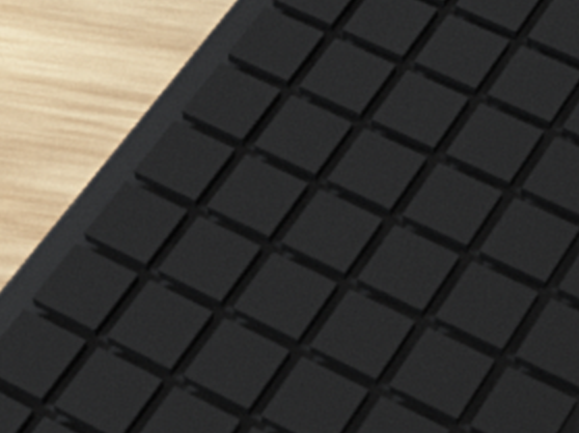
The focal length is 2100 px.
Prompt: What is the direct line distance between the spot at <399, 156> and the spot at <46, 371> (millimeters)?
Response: ~91 millimetres.

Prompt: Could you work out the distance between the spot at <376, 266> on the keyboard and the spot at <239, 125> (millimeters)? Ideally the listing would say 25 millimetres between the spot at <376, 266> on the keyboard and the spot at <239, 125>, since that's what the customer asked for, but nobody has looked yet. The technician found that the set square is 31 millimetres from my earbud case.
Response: ~49 millimetres.

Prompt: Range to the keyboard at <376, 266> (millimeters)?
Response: ~446 millimetres.

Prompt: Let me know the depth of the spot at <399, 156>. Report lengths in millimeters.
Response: ~462 millimetres.

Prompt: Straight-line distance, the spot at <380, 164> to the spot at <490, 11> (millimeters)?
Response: ~50 millimetres.

